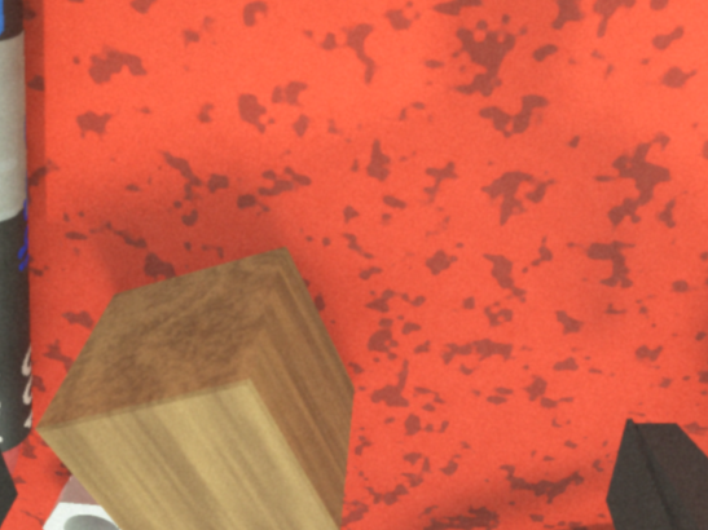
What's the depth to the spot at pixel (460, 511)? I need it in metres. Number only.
0.133
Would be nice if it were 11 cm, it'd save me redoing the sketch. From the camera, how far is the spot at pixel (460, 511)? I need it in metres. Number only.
0.133
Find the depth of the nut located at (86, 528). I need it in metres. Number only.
0.136
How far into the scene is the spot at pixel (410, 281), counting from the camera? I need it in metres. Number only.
0.105
